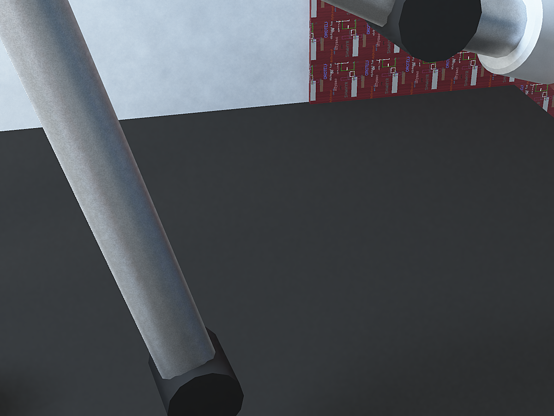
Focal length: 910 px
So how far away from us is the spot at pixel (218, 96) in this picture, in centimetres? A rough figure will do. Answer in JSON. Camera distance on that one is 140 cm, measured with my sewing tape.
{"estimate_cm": 140}

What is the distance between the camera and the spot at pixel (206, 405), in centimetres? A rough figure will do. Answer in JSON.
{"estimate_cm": 65}

